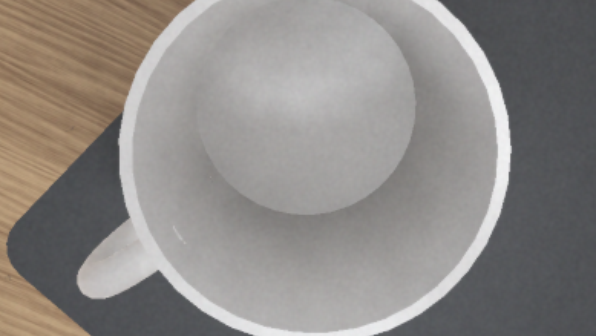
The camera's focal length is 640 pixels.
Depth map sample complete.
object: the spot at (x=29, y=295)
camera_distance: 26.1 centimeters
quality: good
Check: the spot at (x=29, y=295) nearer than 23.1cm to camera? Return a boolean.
false
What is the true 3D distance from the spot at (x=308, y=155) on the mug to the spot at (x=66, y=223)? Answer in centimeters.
9.8
